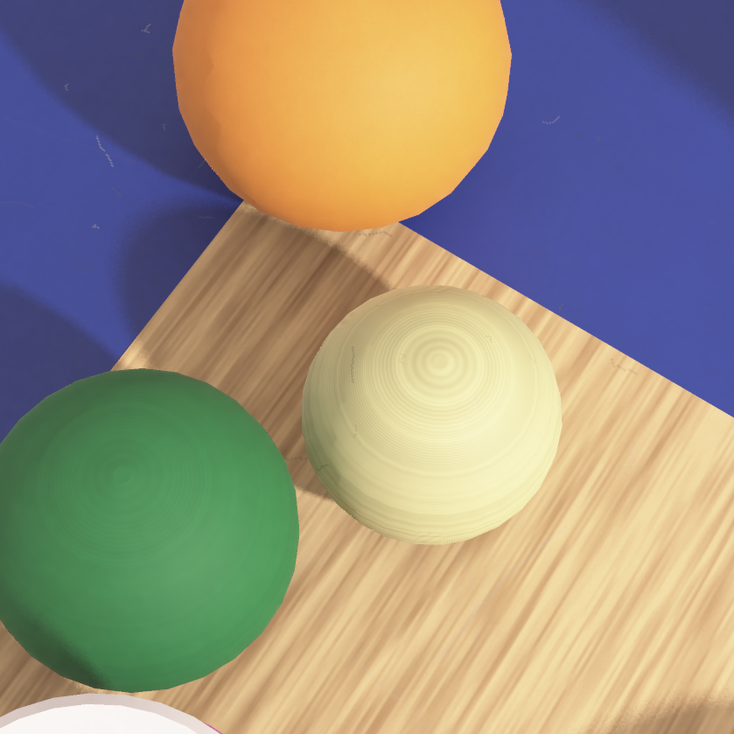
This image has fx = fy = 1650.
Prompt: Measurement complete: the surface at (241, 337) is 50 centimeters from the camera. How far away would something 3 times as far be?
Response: 150 centimeters

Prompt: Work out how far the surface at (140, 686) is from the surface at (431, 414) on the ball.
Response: 10 centimeters

